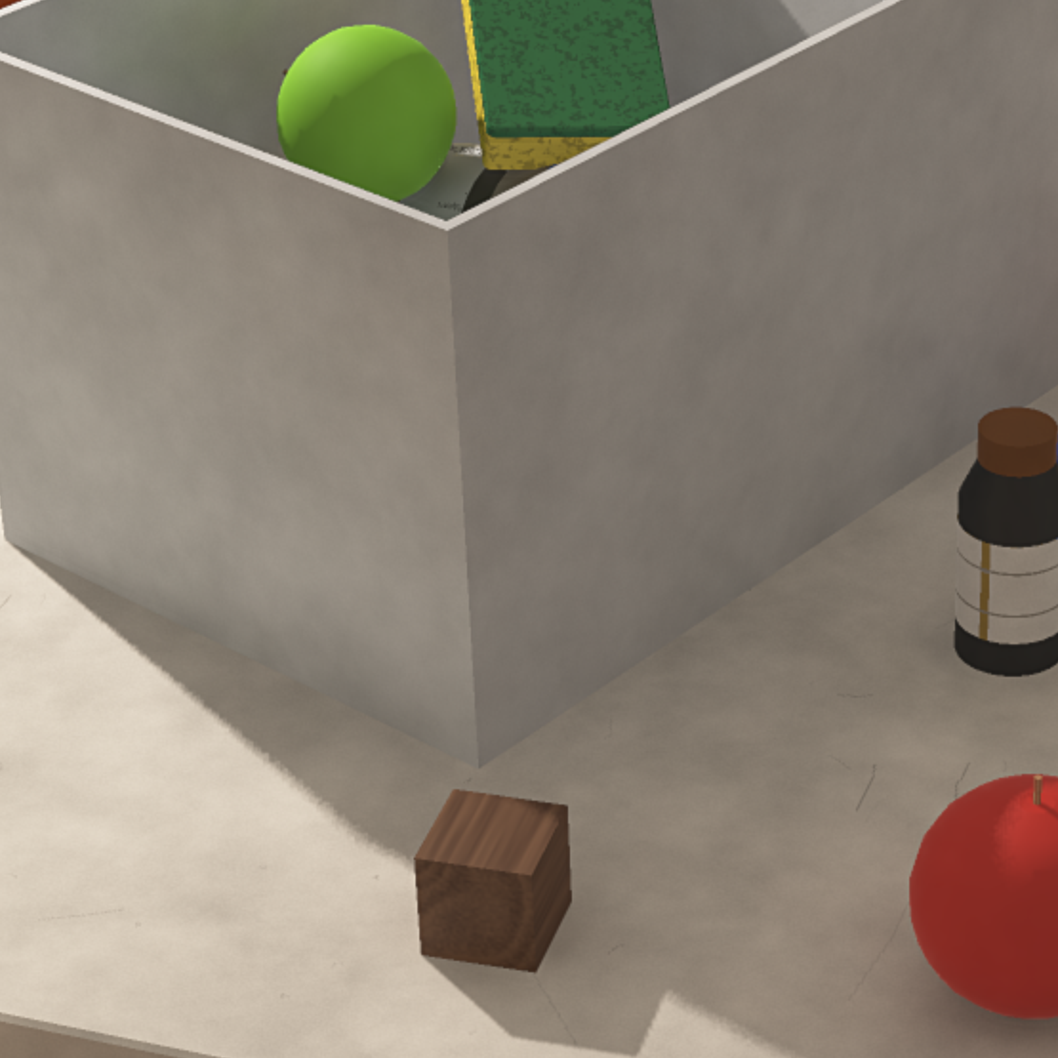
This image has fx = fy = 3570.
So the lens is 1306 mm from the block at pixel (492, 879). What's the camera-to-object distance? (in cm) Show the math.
Distance from the camera = 130.6 cm (given)
No estimate is needed, so the answer is 130.6 cm.
